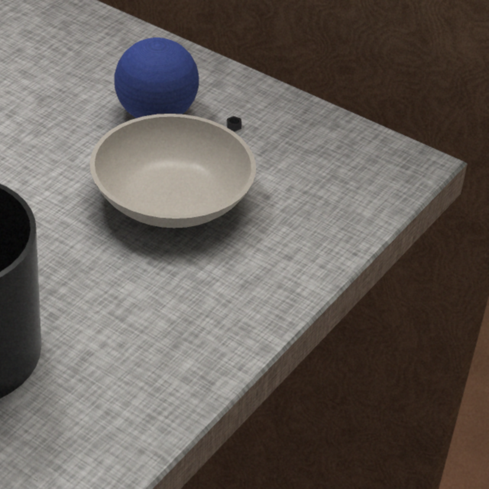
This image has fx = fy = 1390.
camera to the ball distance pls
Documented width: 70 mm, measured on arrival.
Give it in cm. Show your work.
Physical span = 7.0 cm, as given
Edge pixels: (115, 80), (198, 73)
Span in the image = √((198 − 115)² + (80 − 73)²) = 83 px
Depth = focal length × physical span / span in the image = 1390 × 7.0 / 83 = 117.2 cm
